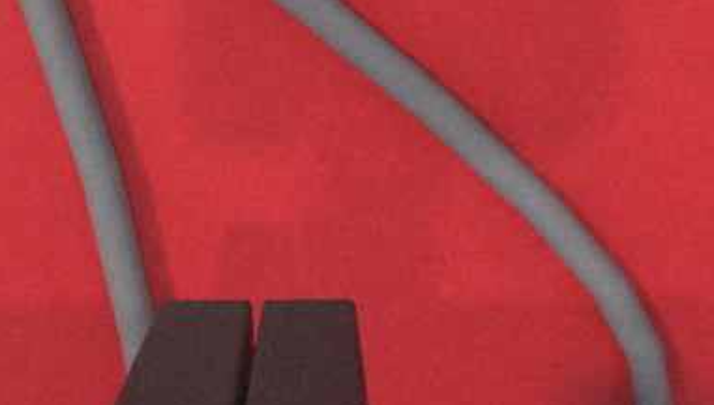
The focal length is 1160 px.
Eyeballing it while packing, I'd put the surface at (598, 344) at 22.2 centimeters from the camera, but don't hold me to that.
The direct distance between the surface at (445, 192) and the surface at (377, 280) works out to 1.7 centimeters.
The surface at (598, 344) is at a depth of 17.3 centimeters.
